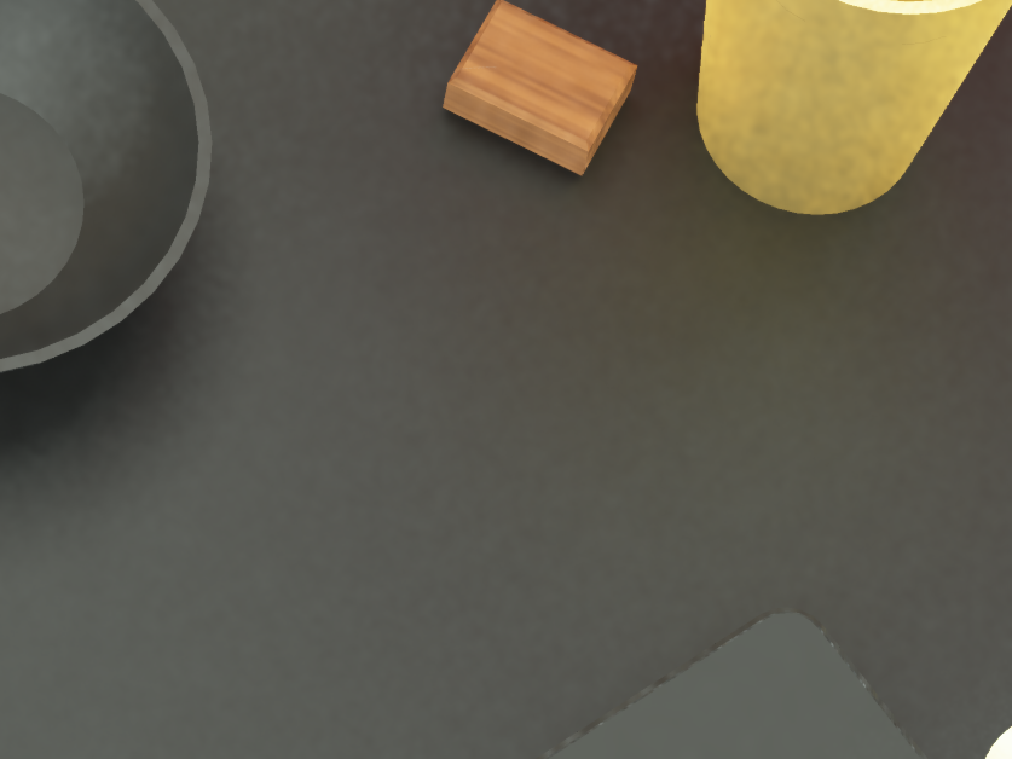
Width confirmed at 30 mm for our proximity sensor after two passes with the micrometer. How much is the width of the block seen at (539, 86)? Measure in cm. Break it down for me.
Depth ~ 118.2 cm
Edge pixels: (467, 50), (611, 121)
Apparent size = sqrt((611 - 467)**2 + (121 - 50)**2) = 161 px
Focal length ~ 5120 px
True size = depth * apparent size / focal length = 118.2 * 161 / 5120 = 3.7 cm
